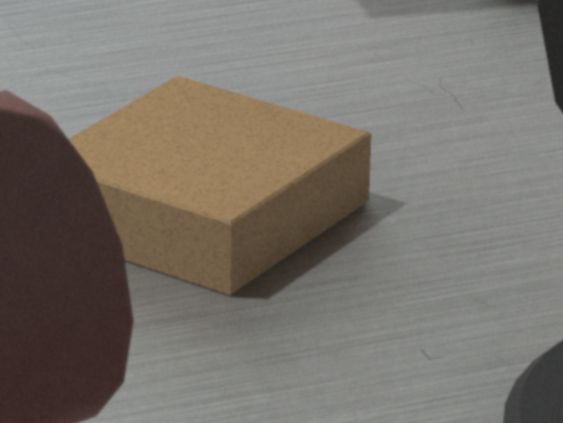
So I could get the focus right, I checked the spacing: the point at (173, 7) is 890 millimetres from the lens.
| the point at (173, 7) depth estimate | 890 millimetres. |
